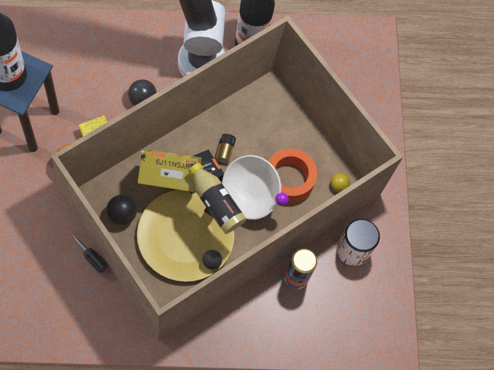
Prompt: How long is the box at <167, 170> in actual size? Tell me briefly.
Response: 11 cm or so.

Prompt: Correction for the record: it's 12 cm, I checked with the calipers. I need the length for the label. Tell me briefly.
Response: 12 cm end to end.

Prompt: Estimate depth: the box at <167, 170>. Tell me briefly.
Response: 230 cm from the camera.

